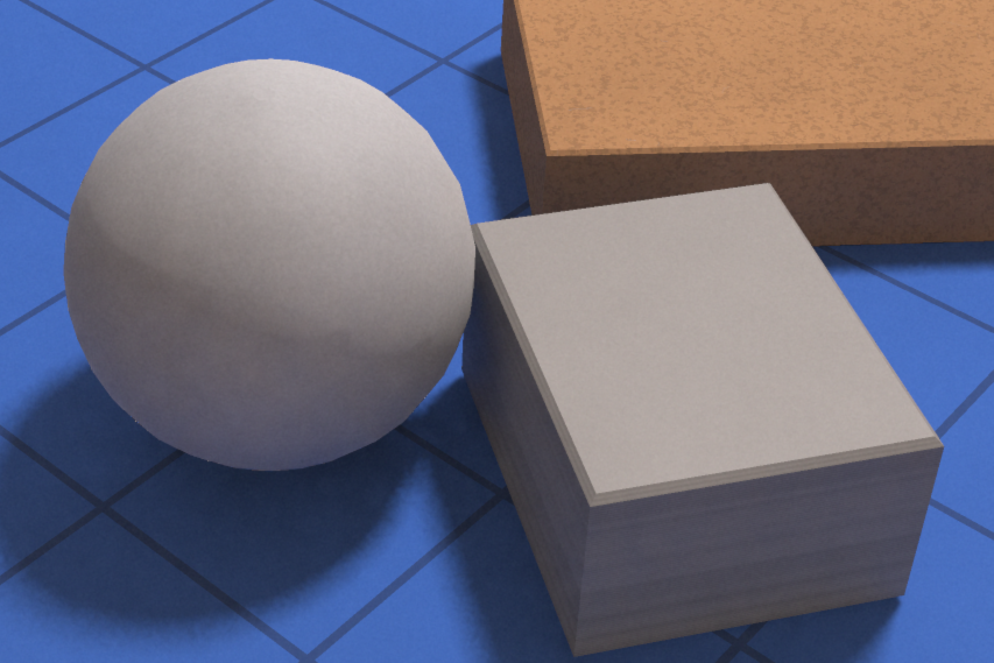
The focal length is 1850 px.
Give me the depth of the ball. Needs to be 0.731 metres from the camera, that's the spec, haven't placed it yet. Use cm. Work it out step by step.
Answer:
Actual size ≈ 6.4 cm
Edge pixels: (112, 134), (425, 395)
Apparent size = √((425 - 112)² + (395 - 134)²) = 408 px
Distance from the camera = focal length · actual size / apparent size = 1850 · 6.4 / 408 = 29.0 cm
